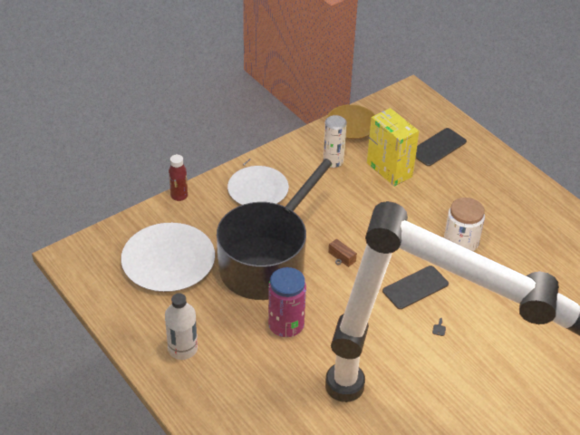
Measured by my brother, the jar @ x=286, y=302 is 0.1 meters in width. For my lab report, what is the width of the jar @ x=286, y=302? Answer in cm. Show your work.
Actual size = 10.0 cm (from the question)
No estimate is needed, so the answer is 10.0 cm.
